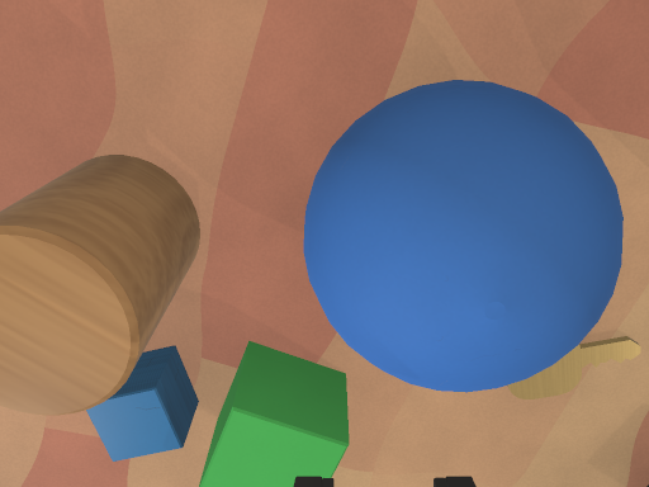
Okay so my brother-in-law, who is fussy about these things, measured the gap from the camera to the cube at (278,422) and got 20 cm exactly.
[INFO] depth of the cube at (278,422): 20 cm
